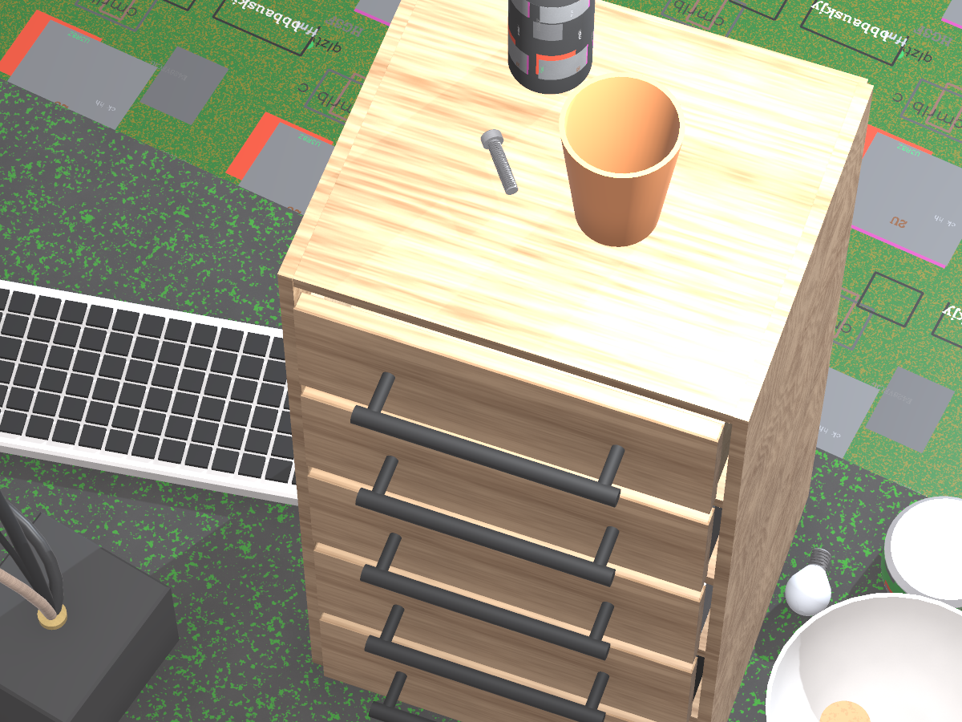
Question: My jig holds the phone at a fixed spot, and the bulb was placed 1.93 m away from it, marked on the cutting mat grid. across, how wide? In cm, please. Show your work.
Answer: Distance from the camera ≈ 193.0 cm (given)
Endpoints: (788, 582), (828, 582)
Apparent size = 828 - 788 = 40 px
Focal length ≈ 3820 px
Real size = distance from the camera · apparent size / focal length = 193.0 · 40 / 3820 = 2.0 cm
